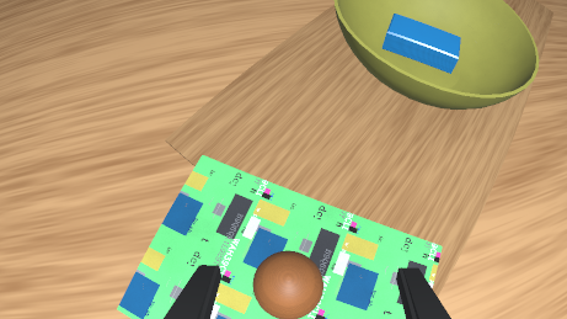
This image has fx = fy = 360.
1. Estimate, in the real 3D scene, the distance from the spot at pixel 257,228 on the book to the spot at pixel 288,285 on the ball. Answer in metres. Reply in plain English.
Roughly 0.063 metres in a straight line.
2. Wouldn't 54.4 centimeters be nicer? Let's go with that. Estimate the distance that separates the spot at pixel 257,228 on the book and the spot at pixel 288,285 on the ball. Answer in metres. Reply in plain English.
I get 0.063 metres.
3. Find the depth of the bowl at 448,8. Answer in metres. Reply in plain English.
Depth: 0.336 metres.
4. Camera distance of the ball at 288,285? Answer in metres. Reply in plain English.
Estimated at 0.175 metres.
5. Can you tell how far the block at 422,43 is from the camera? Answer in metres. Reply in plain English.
0.299 metres.
